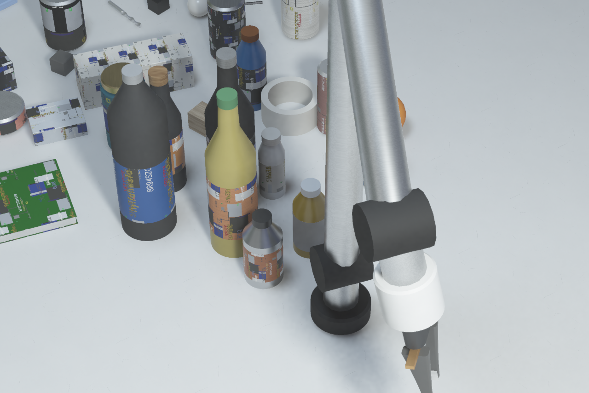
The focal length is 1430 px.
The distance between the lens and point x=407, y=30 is 2.61 m.
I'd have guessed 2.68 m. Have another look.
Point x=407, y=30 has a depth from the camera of 2.61 m.
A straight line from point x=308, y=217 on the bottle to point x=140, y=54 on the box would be 0.51 m long.
